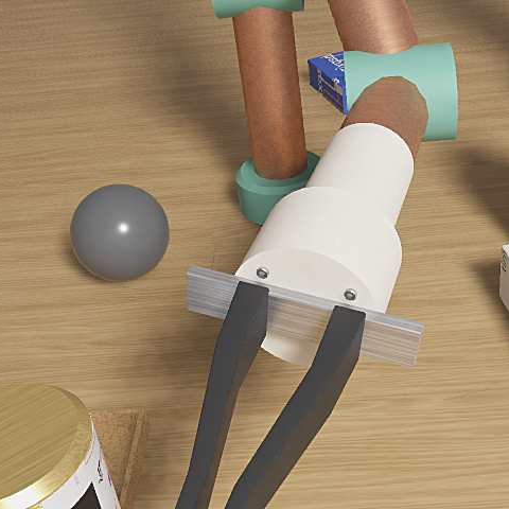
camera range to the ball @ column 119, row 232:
21 inches.
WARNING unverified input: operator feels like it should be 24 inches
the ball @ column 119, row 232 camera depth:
21 inches.
